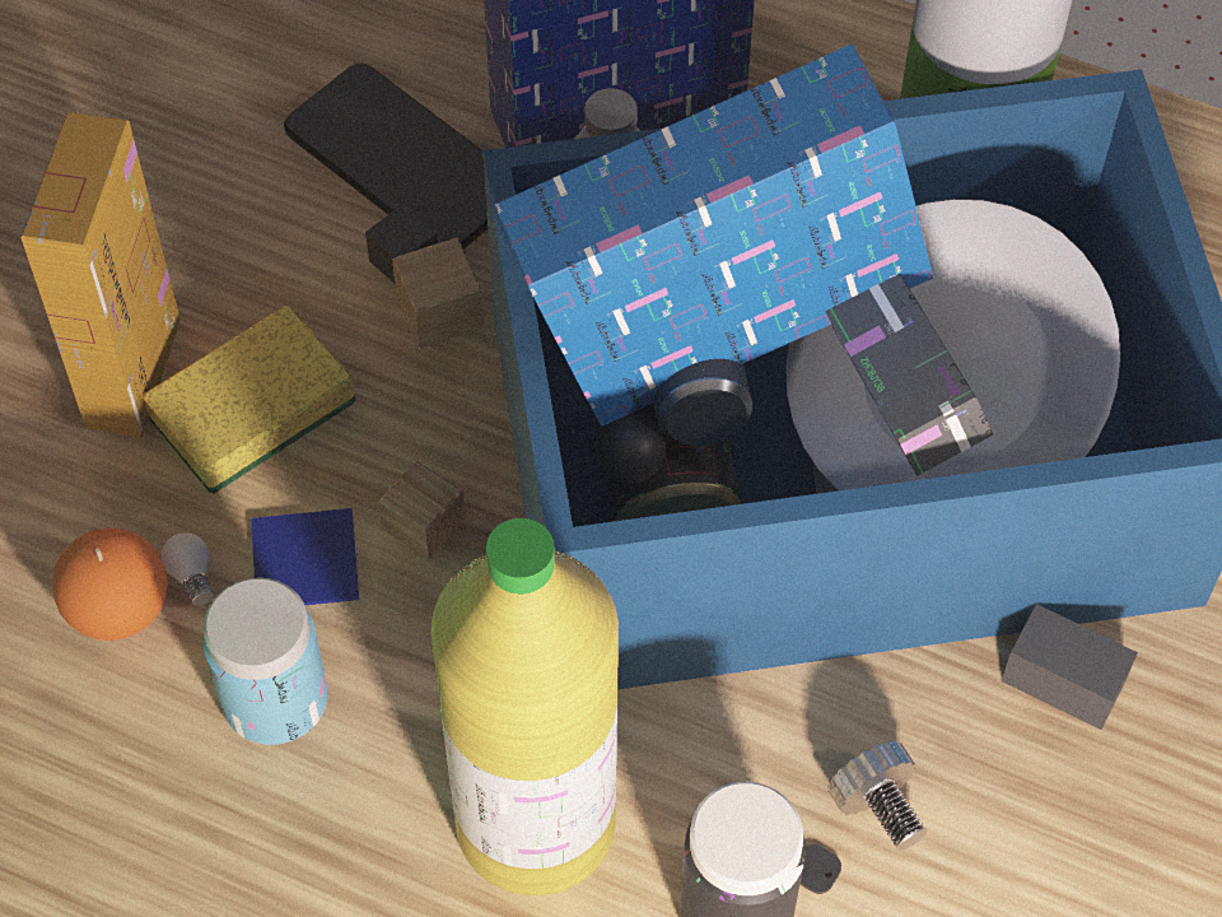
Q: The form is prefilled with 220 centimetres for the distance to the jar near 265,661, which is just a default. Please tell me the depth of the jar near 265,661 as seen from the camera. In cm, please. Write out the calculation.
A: Actual size ≈ 5.9 cm
Endpoints: (211, 674), (319, 647)
Size in the image = sqrt((319 - 211)^2 + (674 - 647)^2) = 111 px
Focal length ≈ 2480 px
Distance from the camera = focal length * actual size / size in the image = 2480 * 5.9 / 111 = 131.8 cm
